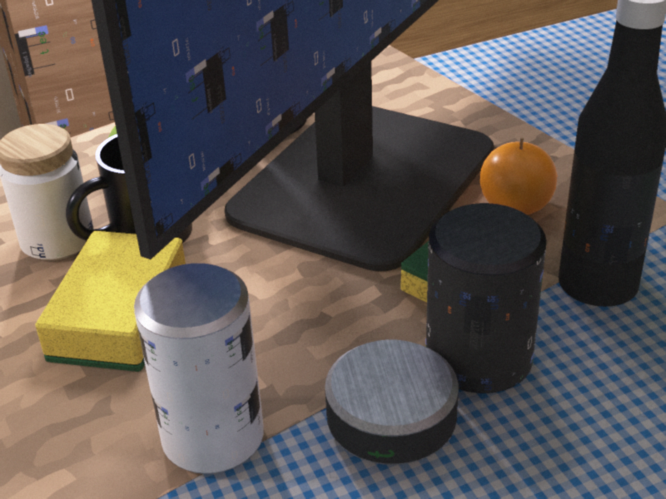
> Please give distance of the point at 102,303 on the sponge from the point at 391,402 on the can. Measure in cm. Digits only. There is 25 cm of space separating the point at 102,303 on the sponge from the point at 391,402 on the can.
25
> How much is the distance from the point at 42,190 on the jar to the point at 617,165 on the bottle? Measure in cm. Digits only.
47.1
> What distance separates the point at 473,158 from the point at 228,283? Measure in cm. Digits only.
41.5
